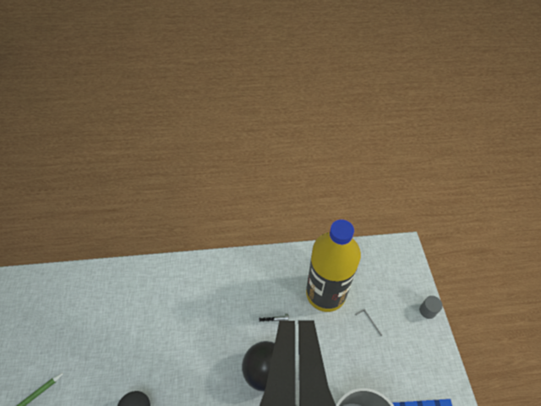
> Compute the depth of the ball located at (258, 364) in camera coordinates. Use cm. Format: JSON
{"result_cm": 53.3}
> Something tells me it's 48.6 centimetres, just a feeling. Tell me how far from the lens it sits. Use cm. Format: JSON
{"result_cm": 53.3}
